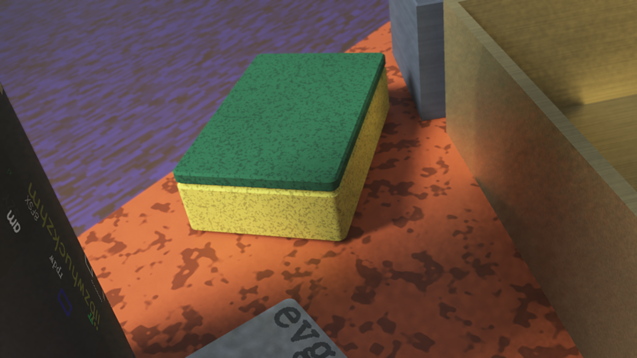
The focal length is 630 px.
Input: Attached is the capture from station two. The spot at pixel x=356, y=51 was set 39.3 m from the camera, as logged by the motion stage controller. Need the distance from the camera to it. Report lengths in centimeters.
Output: Roughly 39.3 cm. The 39.3 m figure must have the wrong number or unit.
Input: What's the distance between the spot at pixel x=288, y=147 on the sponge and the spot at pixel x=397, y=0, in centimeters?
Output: 12.1 cm
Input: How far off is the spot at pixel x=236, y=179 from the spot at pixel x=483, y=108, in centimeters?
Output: 10 cm
